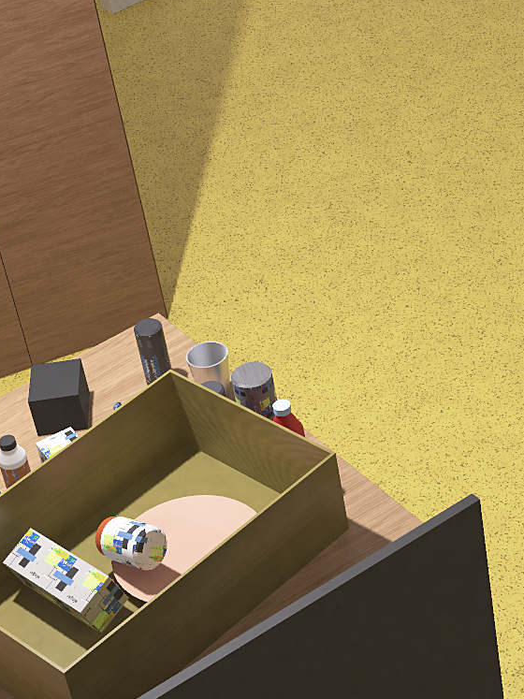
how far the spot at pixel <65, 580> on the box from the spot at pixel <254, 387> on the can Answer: approximately 1.7 ft
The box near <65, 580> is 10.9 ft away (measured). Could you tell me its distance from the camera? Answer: 10.9 ft
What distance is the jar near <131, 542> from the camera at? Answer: approximately 11 ft
